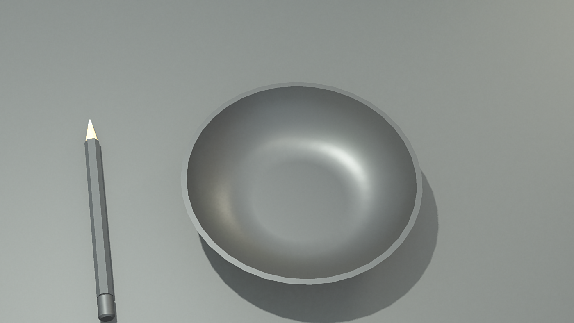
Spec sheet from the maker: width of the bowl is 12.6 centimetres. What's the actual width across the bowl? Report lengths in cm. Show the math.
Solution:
Actual span = 12.6 cm (from the question)
So the width is 12.6 cm.
